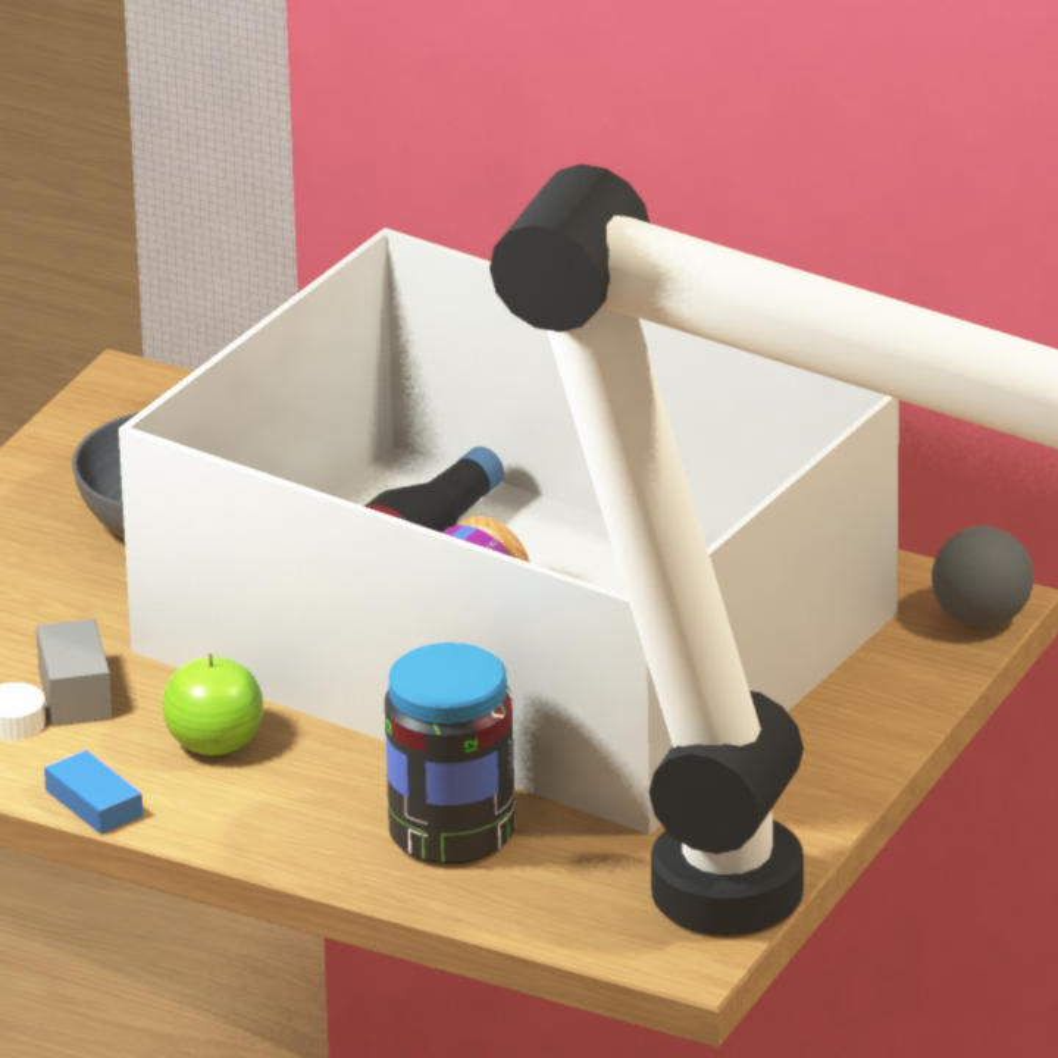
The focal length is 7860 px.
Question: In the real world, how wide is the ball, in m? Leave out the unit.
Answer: 0.06

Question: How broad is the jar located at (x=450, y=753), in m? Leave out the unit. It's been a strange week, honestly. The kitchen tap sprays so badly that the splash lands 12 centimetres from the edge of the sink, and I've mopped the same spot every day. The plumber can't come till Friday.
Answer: 0.08

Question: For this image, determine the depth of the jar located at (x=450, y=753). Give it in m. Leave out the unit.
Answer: 4.86

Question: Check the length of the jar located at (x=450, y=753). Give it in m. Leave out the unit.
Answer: 0.14

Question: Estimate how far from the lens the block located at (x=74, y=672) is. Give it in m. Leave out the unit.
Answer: 5.02

